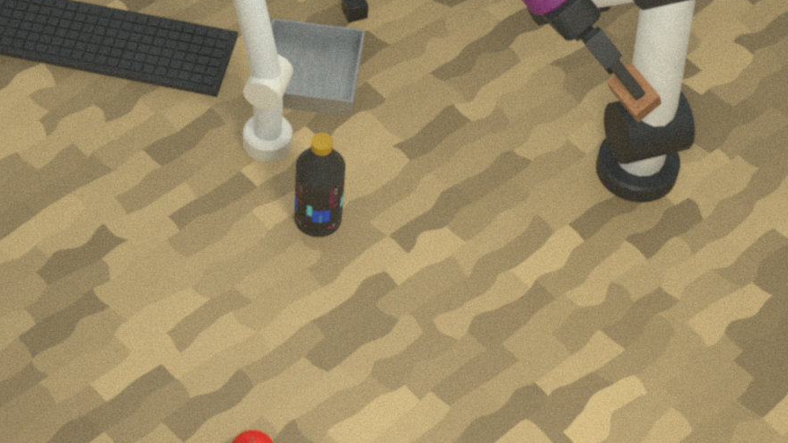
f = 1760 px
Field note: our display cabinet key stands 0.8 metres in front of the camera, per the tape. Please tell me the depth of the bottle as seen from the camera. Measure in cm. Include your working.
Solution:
Actual size ≈ 6.8 cm
Endpoints: (296, 184), (344, 186)
Size in pixels = √((344 - 296)² + (186 - 184)²) = 48 px
Depth = focal length × actual size / size in pixels = 1760 × 6.8 / 48 = 249.3 cm
